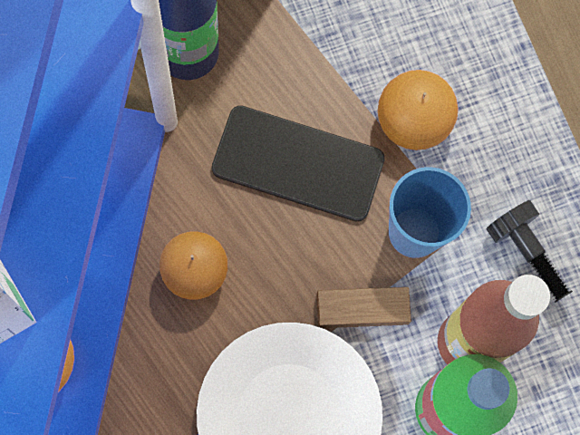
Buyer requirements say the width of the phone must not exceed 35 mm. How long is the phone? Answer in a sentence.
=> The longest visible dimension of the phone is 151 mm.
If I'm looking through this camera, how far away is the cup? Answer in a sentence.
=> The distance from the camera to the cup is 1106 mm.
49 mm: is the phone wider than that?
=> Yes.
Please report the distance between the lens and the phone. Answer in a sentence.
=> The range from the camera to the phone is 1110 mm.
